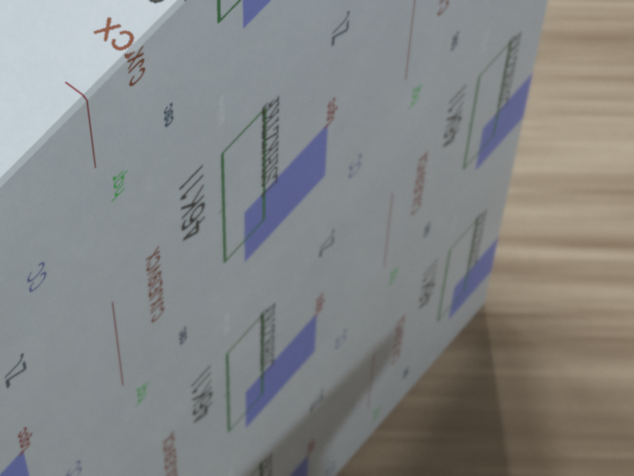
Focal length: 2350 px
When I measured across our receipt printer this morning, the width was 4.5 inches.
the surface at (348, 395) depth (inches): 24.4
